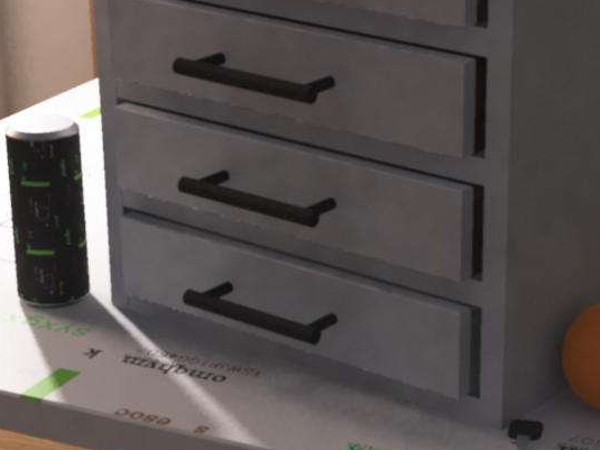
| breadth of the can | 5.1 cm |
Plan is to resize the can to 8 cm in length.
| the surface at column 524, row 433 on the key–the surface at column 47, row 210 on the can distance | 39.4 cm |
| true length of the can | 14 cm |
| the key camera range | 116.9 cm |
